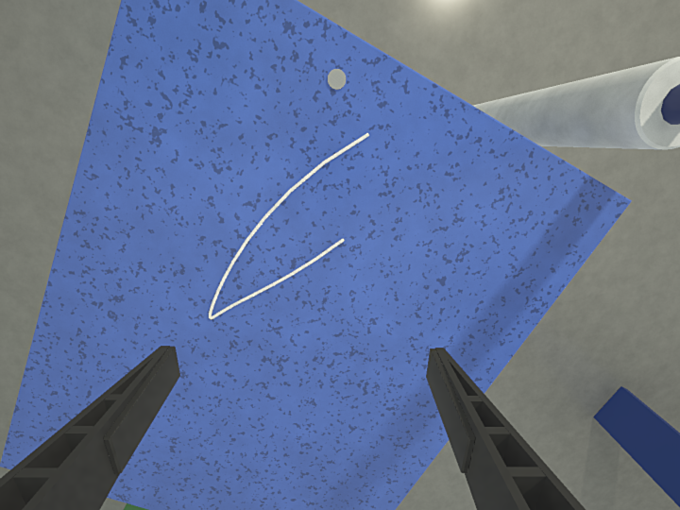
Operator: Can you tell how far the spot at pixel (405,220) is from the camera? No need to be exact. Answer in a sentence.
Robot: I'd say 40 cm.
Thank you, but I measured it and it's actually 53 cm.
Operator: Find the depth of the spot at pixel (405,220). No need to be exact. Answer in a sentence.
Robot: No need to estimate: it's 53 cm.
